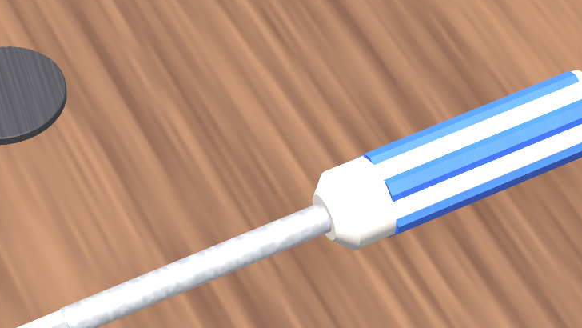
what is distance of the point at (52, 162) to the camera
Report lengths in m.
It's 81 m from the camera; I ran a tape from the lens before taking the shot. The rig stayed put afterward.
That 81 m doesn't fit this picture. I'd estimate 0.42 m.
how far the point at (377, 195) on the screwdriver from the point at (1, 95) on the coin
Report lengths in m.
0.08 m
